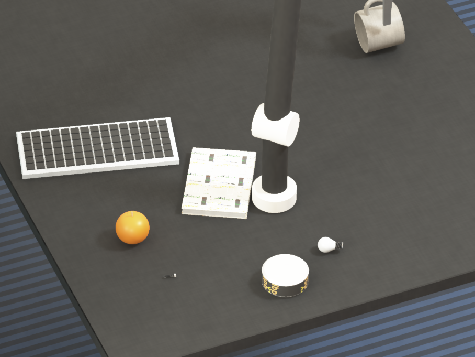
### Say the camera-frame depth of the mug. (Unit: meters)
5.44 m.

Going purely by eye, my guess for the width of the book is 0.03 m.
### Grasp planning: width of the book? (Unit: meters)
0.12 m.

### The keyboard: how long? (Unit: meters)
0.3 m.

